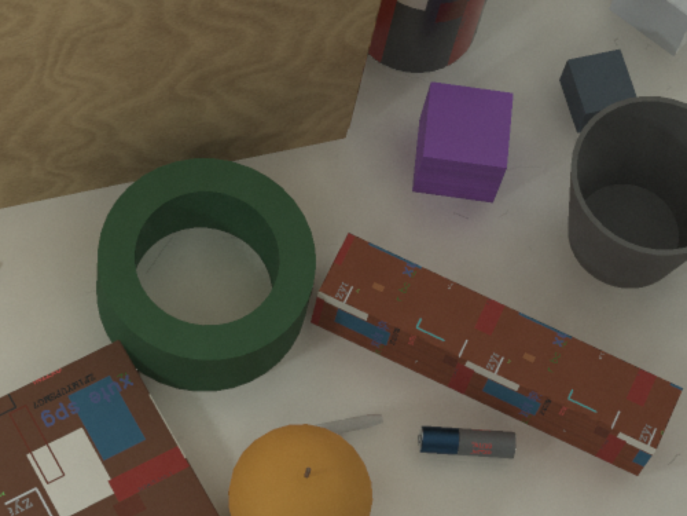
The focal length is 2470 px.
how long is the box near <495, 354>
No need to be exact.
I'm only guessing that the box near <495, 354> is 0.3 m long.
~0.2 m.
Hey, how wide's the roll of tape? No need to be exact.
~0.1 m.
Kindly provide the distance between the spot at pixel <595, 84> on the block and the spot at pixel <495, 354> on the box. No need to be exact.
~0.2 m.
